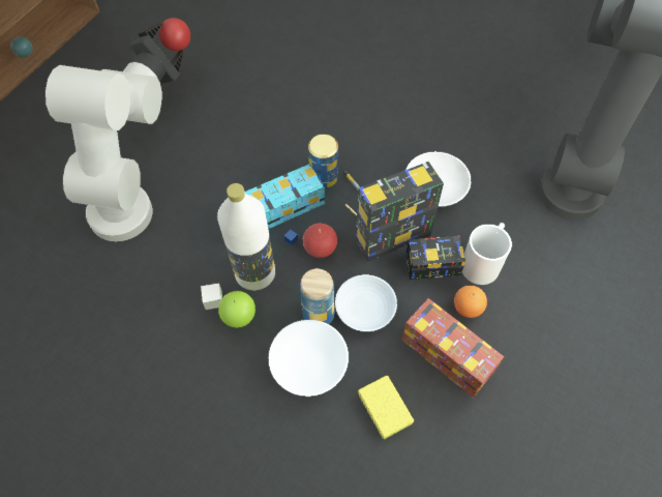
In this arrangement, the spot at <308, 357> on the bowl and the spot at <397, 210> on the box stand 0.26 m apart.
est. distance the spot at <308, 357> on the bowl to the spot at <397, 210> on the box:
0.26 m.
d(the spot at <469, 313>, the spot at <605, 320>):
0.22 m.
